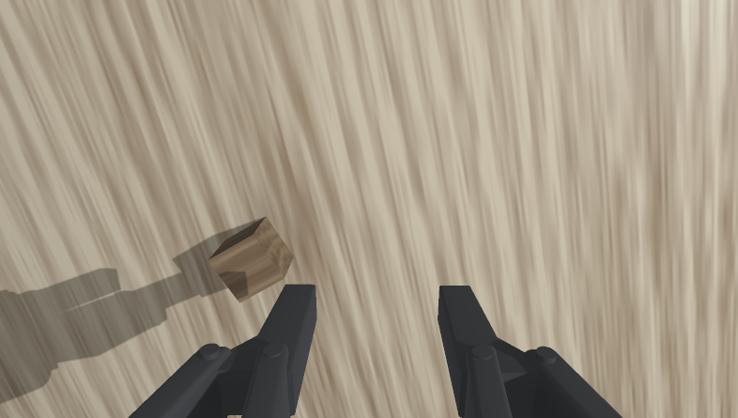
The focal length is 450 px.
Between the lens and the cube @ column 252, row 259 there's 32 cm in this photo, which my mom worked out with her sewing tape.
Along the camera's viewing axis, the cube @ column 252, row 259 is 32 cm out.
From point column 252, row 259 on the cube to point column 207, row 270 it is 6.8 cm.
